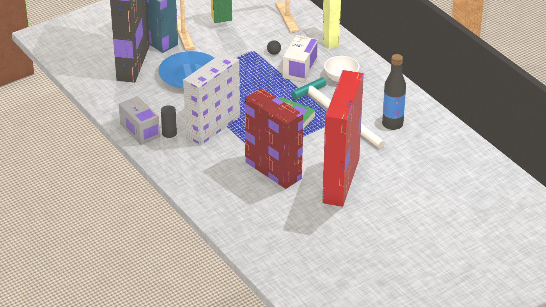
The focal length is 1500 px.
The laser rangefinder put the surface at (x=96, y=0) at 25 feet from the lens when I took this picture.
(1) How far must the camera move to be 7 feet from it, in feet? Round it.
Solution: 18 feet.
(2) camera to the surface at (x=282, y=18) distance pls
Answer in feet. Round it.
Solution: 19 feet.
